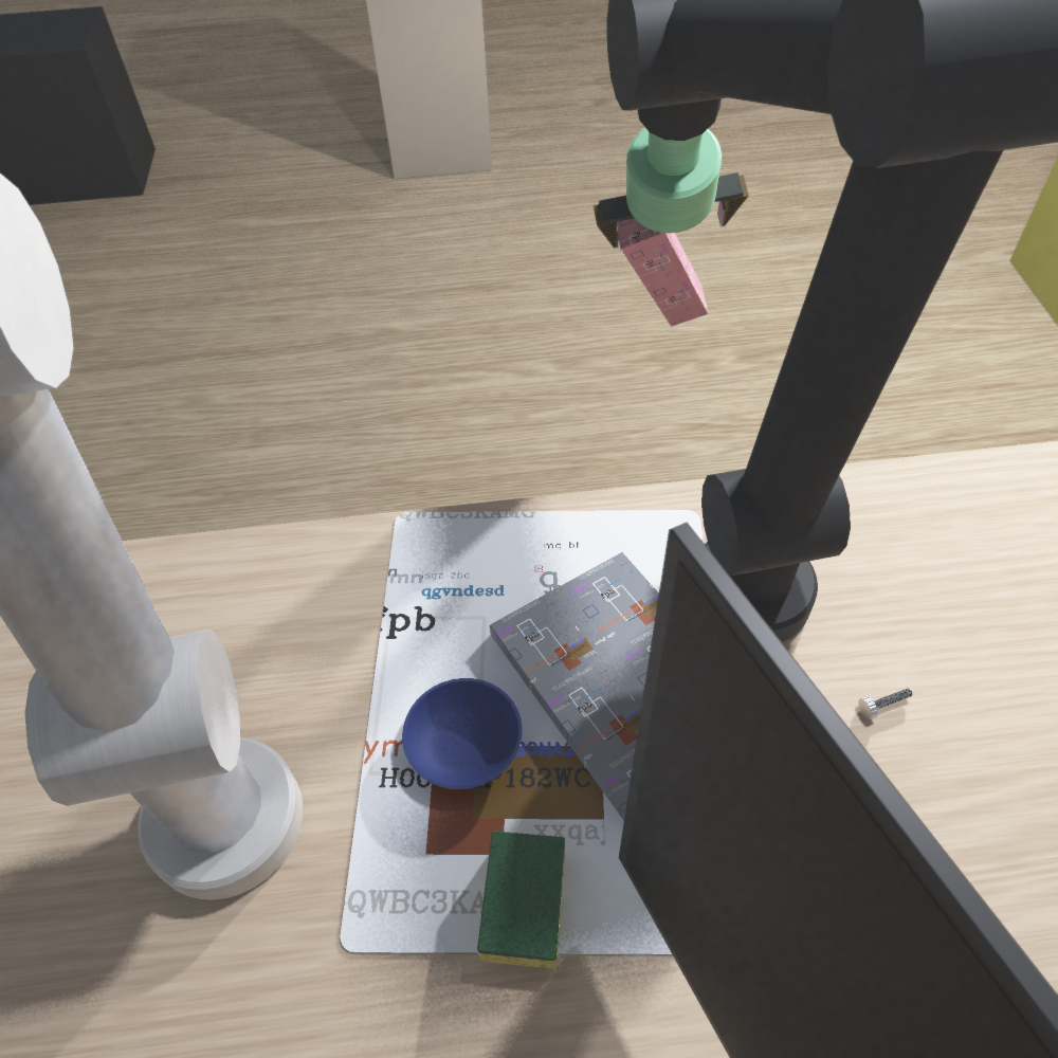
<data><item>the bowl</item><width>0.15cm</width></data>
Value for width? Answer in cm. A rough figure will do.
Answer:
0.15cm can't be right. It looks like about 10cm.
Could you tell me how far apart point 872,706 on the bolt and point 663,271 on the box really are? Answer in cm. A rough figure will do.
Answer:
48cm
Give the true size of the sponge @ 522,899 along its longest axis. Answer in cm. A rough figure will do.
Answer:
9cm
